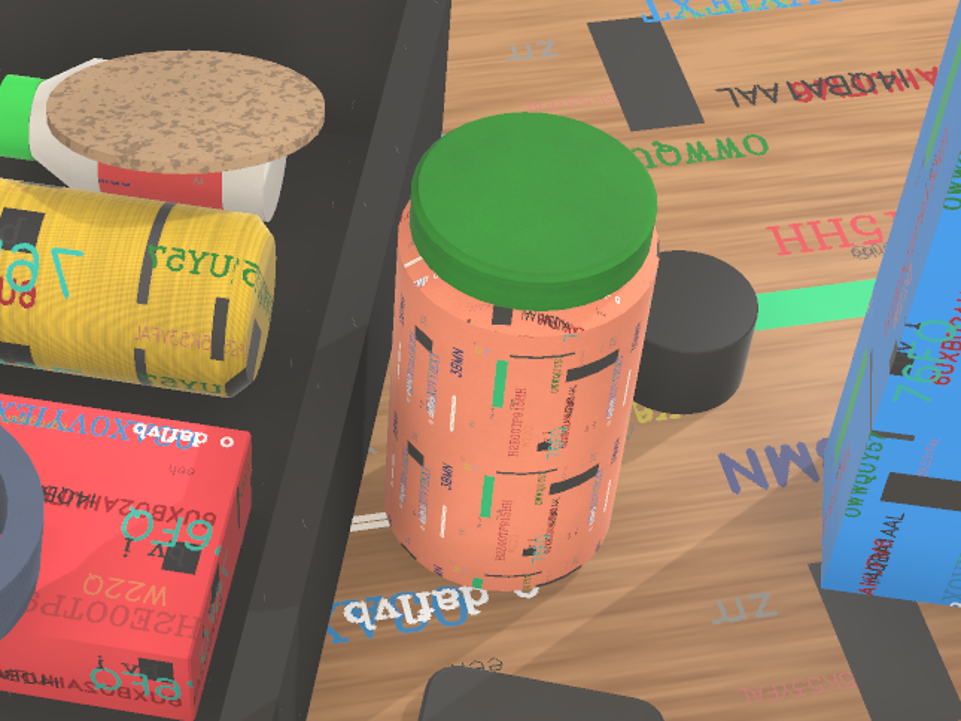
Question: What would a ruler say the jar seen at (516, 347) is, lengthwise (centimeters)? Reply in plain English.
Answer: The true length of the jar seen at (516, 347), not its pixel size, is 15.4 cm.

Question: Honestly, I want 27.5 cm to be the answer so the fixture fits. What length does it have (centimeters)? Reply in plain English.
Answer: The longest visible dimension of the jar seen at (516, 347) is 15.4 cm.

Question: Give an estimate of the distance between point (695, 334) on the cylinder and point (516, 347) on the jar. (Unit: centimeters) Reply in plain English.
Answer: The segment joining point (695, 334) on the cylinder and point (516, 347) on the jar has a length of 14.4 cm.

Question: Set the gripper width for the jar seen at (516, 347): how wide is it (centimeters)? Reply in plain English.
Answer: The jar seen at (516, 347) measures 7.2 cm across.

